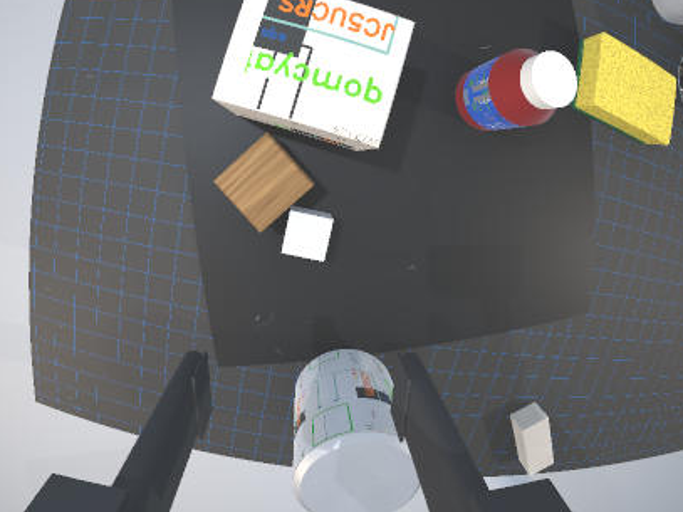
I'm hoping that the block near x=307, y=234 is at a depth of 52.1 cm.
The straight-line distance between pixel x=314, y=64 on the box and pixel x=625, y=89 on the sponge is 24.1 cm.
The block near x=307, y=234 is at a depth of 26.1 cm.
